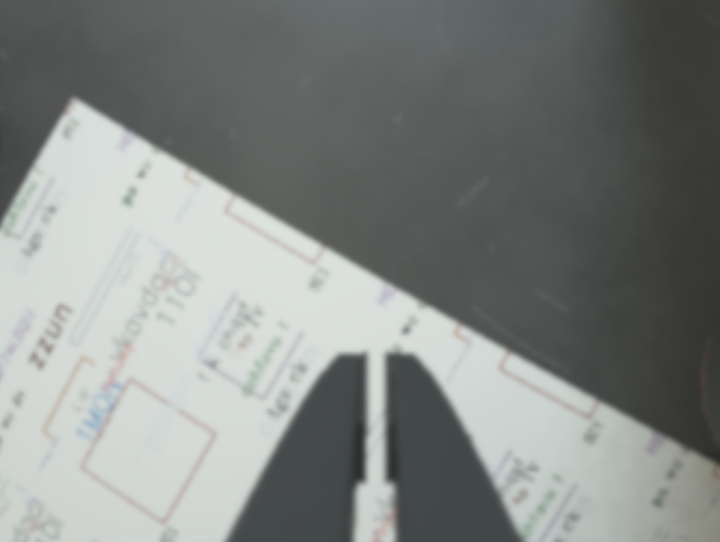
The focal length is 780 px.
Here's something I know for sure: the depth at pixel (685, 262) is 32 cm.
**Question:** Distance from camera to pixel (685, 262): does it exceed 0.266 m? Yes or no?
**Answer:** yes

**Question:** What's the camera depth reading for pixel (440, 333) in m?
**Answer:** 0.324

